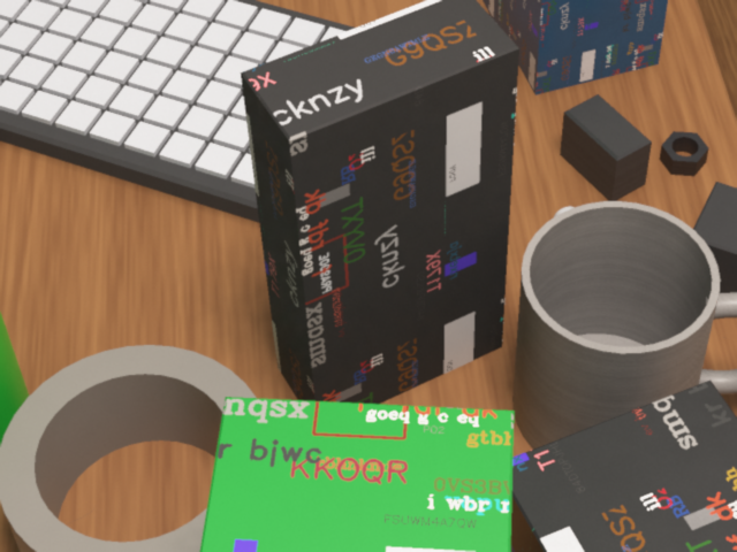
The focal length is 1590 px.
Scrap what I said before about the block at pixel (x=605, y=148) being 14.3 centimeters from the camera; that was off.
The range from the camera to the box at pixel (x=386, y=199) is 58 centimeters.
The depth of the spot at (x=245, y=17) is 81 centimeters.
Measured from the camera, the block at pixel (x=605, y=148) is 72.6 centimeters away.
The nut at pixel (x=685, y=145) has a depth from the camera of 76.1 centimeters.
